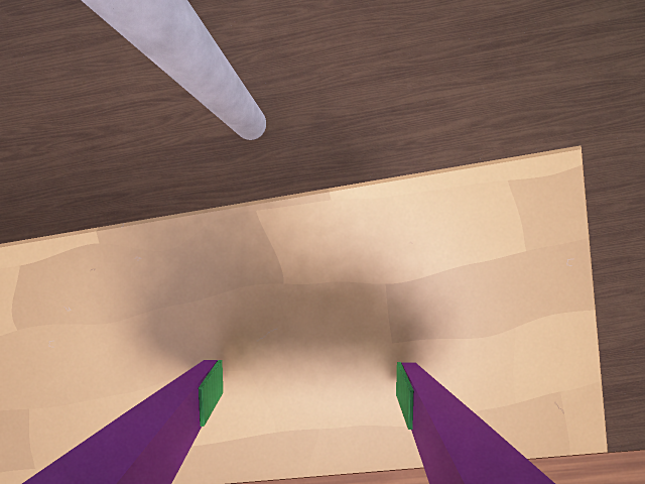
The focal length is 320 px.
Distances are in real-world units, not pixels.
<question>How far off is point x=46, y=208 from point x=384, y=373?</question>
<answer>About 112.5 cm</answer>
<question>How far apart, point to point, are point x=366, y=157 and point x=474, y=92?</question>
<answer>About 33.9 cm</answer>
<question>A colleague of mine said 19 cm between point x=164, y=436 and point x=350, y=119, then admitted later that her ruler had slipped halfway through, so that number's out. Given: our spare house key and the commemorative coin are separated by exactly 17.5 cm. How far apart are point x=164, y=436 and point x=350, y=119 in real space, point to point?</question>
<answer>About 87.4 cm</answer>
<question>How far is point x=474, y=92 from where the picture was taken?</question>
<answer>About 85.9 cm</answer>
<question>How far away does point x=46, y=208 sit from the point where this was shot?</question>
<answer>About 91 cm</answer>
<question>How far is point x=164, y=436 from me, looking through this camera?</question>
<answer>About 10.8 cm</answer>
